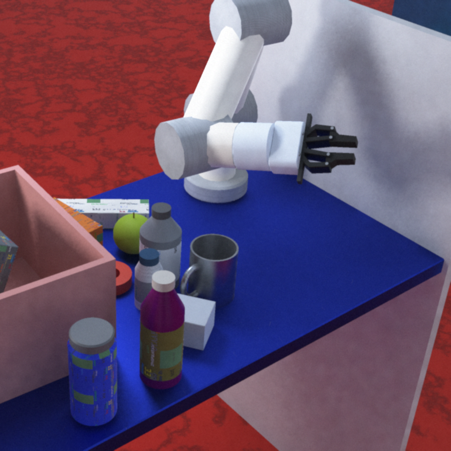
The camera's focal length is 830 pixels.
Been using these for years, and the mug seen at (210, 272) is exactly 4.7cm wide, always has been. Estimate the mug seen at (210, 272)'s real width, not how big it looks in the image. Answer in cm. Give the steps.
Physical span = 4.7 cm (your figure)
Answer: 4.7 cm
